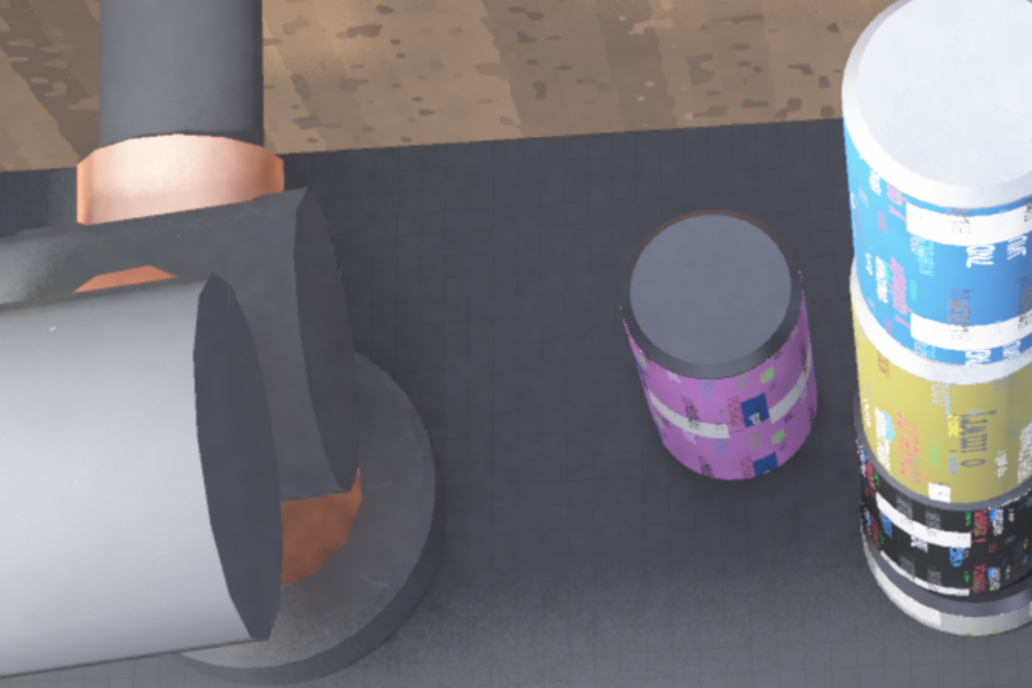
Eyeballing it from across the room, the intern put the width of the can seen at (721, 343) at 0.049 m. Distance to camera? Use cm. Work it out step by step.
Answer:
Real span ≈ 6.3 cm
Edge pixels: (636, 359), (808, 330)
Span in pixels = sqrt((808 - 636)^2 + (359 - 330)^2) = 174 px
Focal length ≈ 2700 px
Depth = focal length * real span / span in pixels = 2700 * 6.3 / 174 = 97.8 cm
